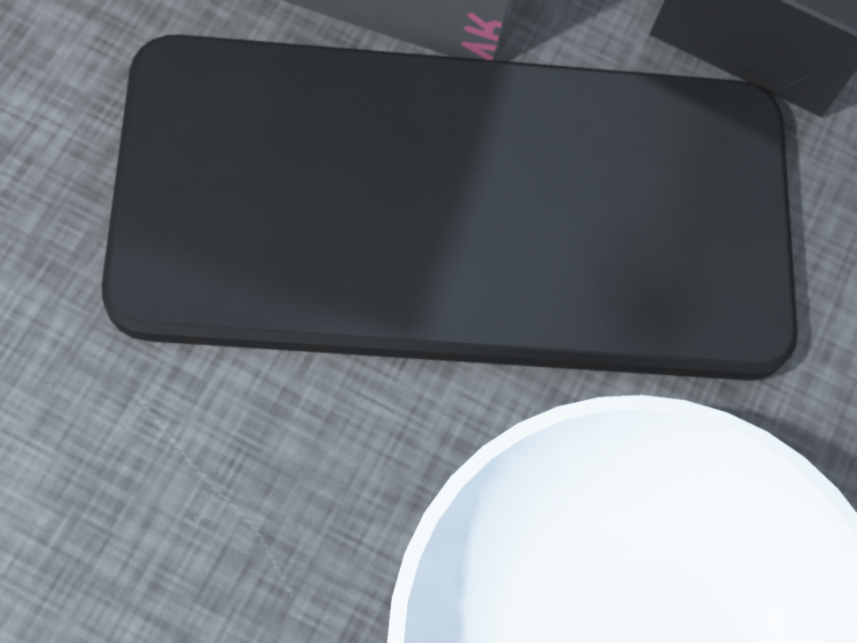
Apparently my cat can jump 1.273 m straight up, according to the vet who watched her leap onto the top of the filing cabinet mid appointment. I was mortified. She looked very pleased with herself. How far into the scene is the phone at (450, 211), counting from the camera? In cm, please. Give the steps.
Real size ≈ 15.4 cm
Edges: (114, 184), (790, 228)
Apparent size = √((790 − 114)² + (228 − 184)²) = 677 px
Focal length ≈ 1380 px
Depth = focal length × real size ÷ apparent size = 1380 × 15.4 ÷ 677 = 31.4 cm
